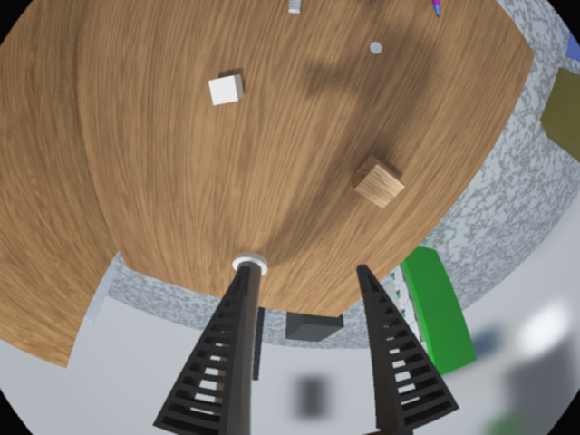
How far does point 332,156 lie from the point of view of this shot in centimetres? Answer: approx. 33.6cm
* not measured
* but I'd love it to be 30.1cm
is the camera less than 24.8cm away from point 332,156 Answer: no
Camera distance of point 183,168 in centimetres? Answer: approx. 35.6cm
